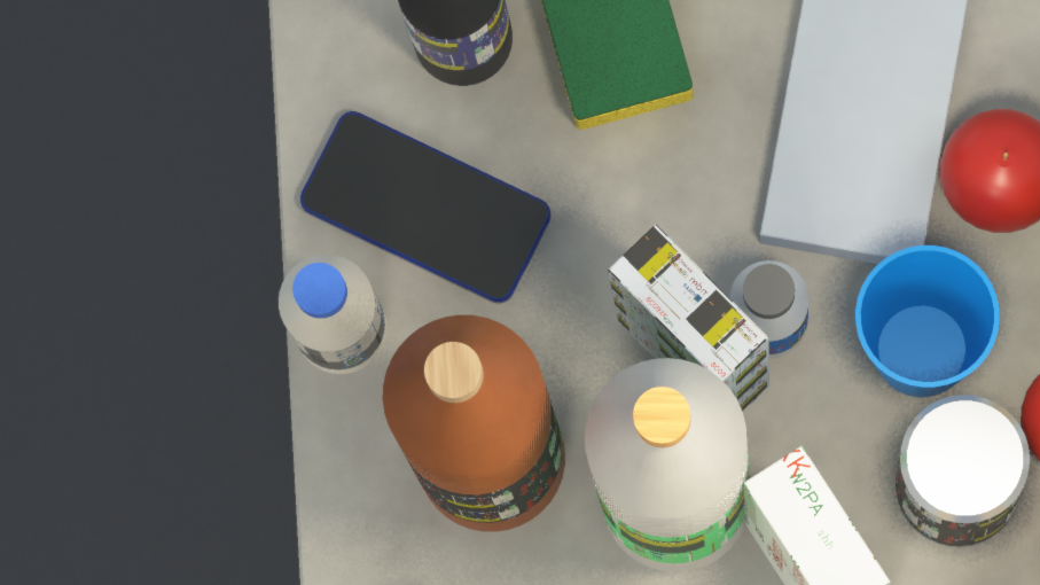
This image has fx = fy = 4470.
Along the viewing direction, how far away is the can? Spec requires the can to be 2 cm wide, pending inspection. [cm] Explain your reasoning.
Actual size ≈ 7.3 cm
Edge pixels: (899, 456), (1024, 484)
Size in pixels = √((1024 - 899)² + (484 - 456)²) = 128 px
Depth = focal length · actual size / size in pixels = 4470 · 7.3 / 128 = 254.9 cm
